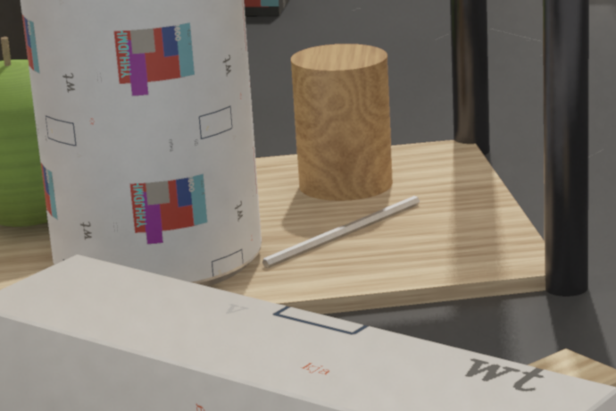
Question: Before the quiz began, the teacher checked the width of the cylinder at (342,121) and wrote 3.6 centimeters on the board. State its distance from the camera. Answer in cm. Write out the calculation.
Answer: Physical size ≈ 3.6 cm, as given
Edges: (295, 125), (390, 119)
Size in pixels = √((390 - 295)² + (125 - 119)²) = 95 px
Focal length ≈ 1880 px
Distance from the camera = focal length × physical size / size in pixels = 1880 × 3.6 / 95 = 71.2 cm
